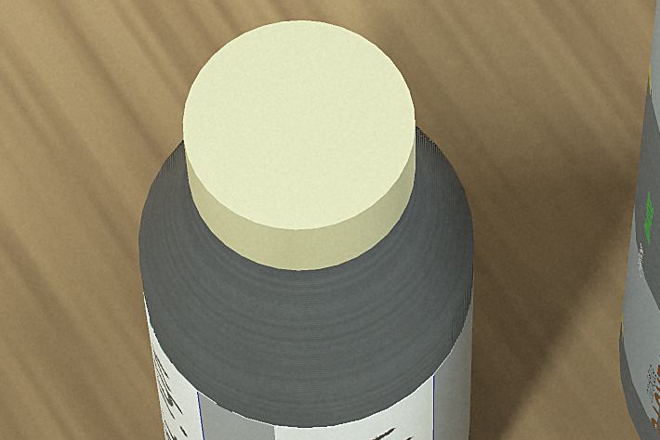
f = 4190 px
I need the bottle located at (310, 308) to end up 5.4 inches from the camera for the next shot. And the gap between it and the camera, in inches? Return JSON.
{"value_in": 21.8}

